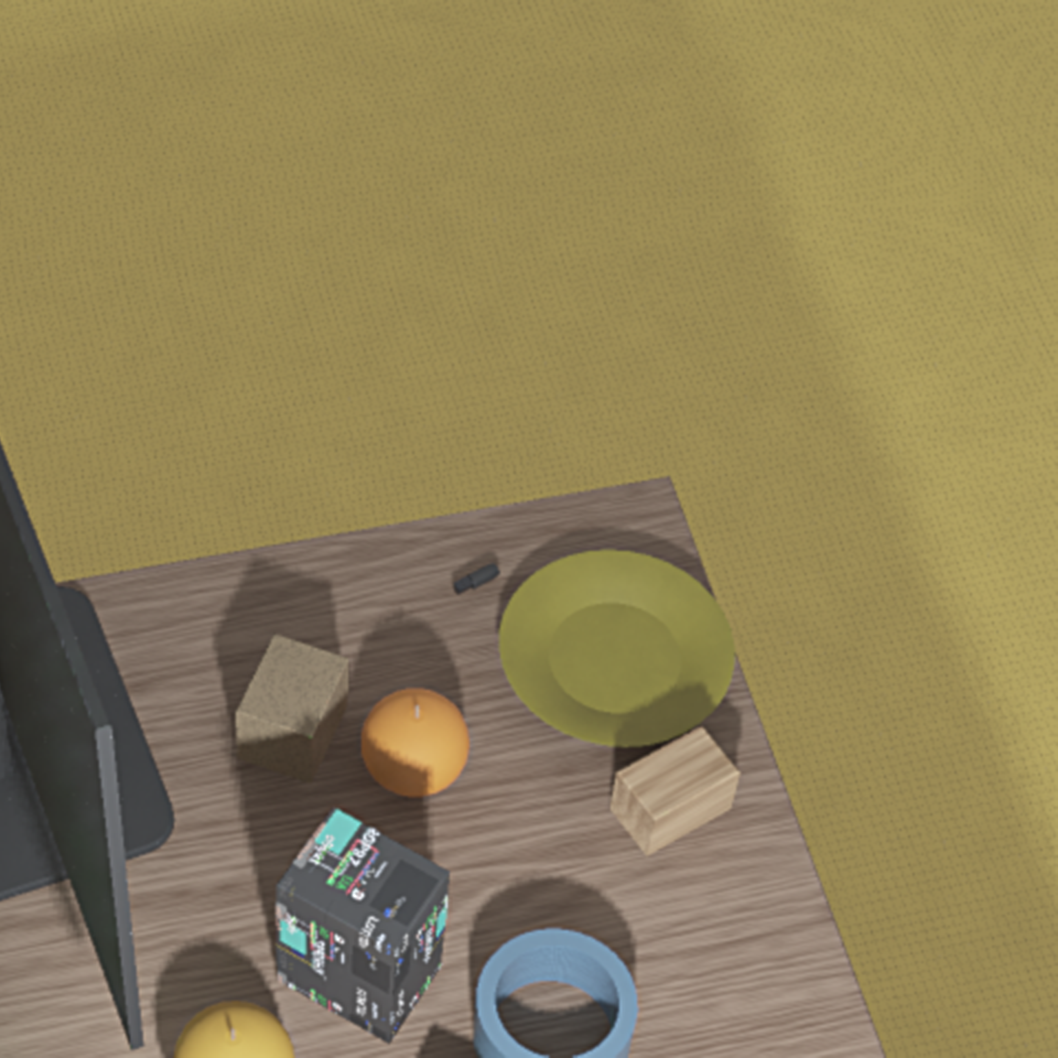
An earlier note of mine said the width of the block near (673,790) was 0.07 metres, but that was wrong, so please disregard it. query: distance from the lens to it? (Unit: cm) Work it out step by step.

True span ≈ 5.7 cm
Edges: (653, 752), (695, 826)
Span in the image = √((695 - 653)² + (826 - 752)²) = 85 px
Focal length ≈ 2710 px
Distance from the camera = focal length × true span / span in the image = 2710 × 5.7 / 85 = 181.7 cm
